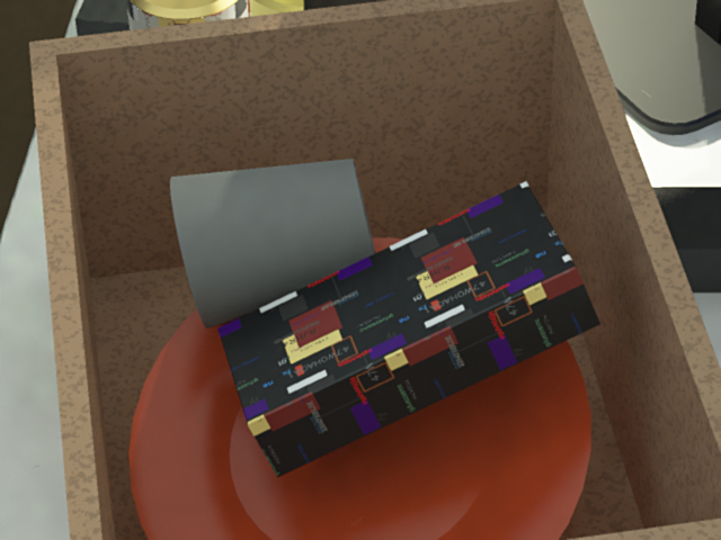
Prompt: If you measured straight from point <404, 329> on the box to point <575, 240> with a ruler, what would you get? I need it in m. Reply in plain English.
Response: Looks like 0.22 m.

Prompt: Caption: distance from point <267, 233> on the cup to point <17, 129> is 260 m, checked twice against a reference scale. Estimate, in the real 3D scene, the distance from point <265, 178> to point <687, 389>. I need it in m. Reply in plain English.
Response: Roughly 0.24 m in a straight line.

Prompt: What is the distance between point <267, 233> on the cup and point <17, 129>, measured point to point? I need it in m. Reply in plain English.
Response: That 260 m doesn't fit this picture. I'd estimate 1.07 m.

